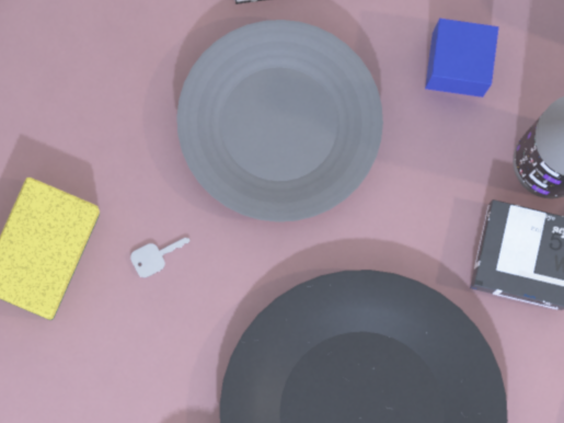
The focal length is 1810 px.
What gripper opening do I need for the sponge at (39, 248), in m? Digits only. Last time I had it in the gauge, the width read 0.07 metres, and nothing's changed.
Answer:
0.07
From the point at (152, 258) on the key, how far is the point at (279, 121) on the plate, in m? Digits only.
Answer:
0.17
